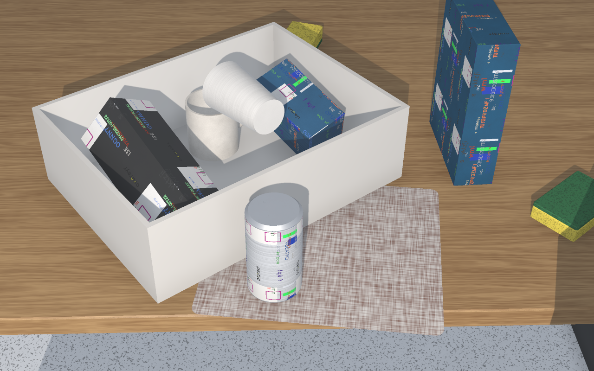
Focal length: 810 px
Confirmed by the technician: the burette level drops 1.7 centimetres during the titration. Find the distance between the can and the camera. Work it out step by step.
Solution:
Real size ≈ 6.4 cm
Edge pixels: (246, 247), (302, 247)
Apparent size = 302 − 246 = 56 px
Depth = focal length × real size ÷ apparent size = 810 × 6.4 ÷ 56 = 92.6 cm
